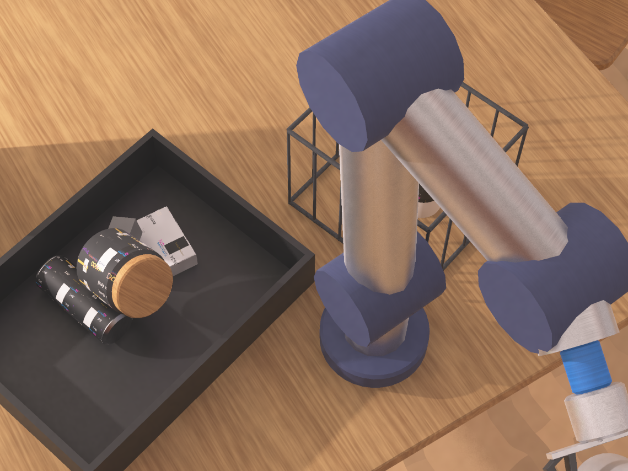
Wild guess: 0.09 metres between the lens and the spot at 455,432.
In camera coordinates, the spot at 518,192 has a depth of 1.16 metres.
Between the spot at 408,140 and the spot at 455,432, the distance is 1.47 metres.
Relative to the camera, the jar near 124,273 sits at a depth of 1.47 metres.
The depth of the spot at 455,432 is 2.5 metres.
